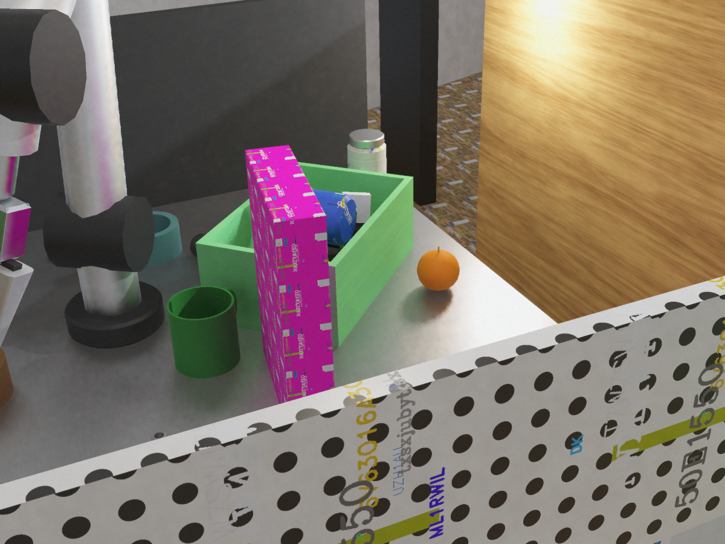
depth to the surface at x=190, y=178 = 159.6 cm
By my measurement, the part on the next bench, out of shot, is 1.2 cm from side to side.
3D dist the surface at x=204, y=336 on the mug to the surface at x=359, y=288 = 23 cm
